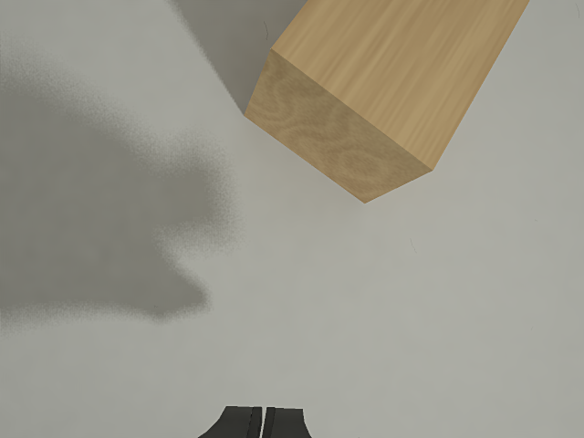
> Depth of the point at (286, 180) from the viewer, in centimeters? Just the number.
16.4
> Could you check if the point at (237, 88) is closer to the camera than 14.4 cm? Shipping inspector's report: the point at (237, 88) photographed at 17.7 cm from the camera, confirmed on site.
No.
